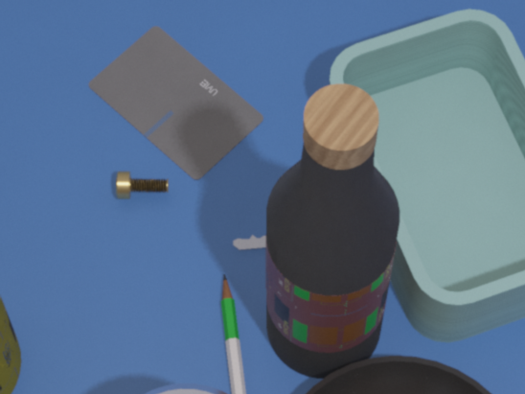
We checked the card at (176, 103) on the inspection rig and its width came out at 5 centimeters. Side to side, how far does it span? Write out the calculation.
Real size = 5.0 cm (from the question)
No estimate is needed, so the answer is 5.0 cm.
